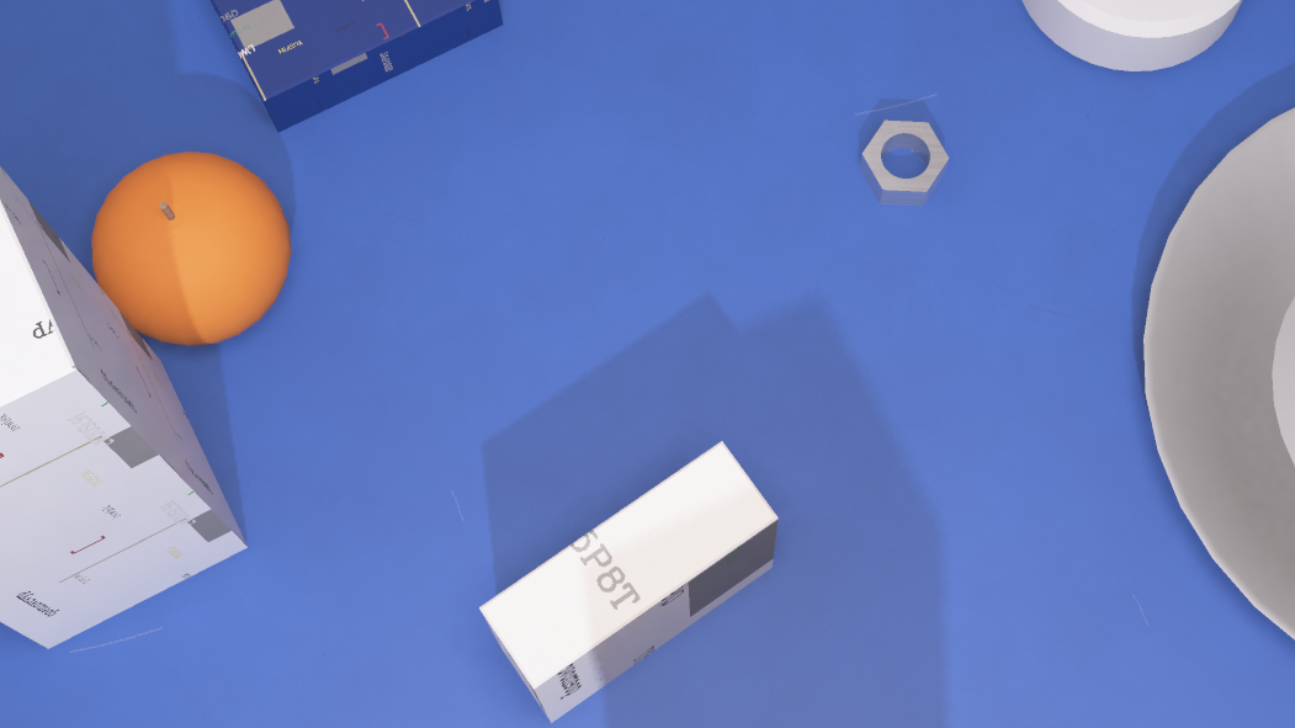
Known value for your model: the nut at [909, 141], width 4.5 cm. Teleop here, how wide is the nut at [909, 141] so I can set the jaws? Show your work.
Real size ≈ 4.5 cm (from the question)
There's nothing to calculate: the width is 4.5 cm.
